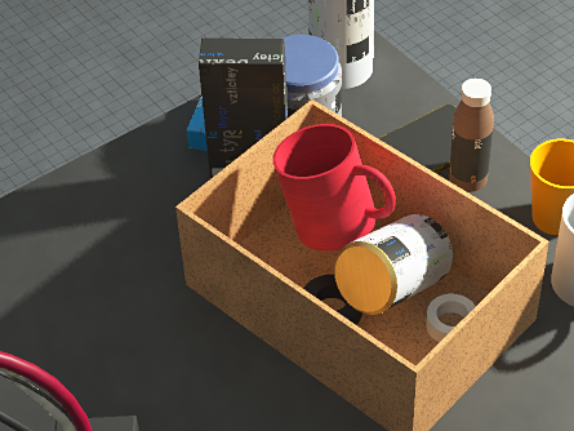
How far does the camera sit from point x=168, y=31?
10.2 feet.
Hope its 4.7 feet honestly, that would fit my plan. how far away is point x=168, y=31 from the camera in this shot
10.2 feet.
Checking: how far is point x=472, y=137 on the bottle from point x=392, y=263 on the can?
0.7 feet.
